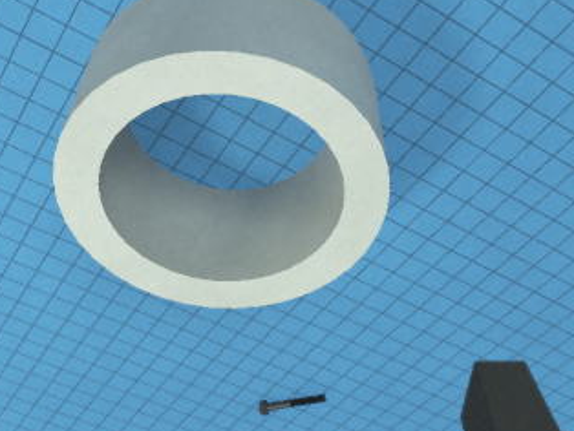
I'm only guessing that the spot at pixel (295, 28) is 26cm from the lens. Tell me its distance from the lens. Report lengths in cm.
Depth: 22.4cm.
